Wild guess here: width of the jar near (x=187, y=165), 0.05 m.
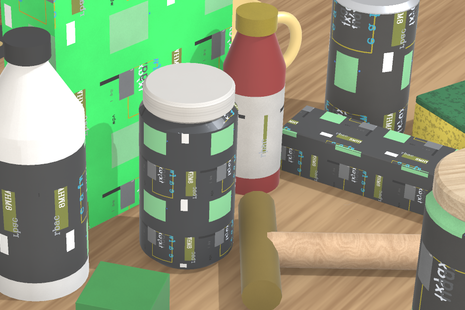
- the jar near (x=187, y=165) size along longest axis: 0.14 m
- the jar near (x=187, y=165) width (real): 0.07 m
